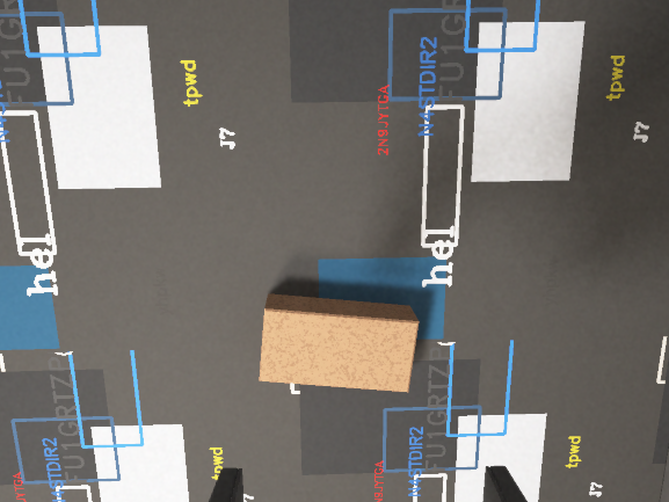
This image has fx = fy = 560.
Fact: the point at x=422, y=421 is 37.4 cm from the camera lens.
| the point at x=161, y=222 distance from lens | 33.6 cm. |
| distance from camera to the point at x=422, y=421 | 37.4 cm. |
